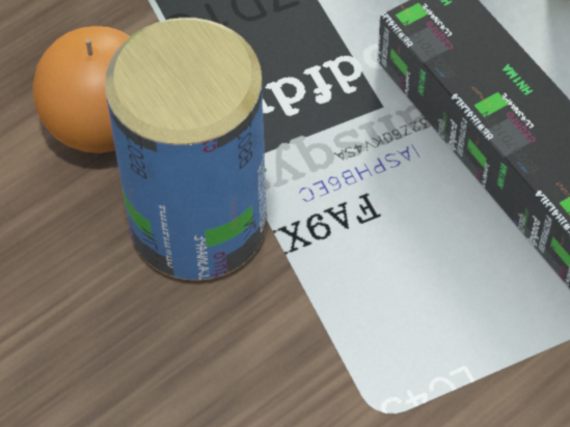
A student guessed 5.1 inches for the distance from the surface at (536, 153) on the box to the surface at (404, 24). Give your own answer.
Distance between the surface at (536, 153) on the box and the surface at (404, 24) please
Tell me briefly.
roughly 3.8 inches
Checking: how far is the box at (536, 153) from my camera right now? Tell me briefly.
Its depth is about 29.2 inches.
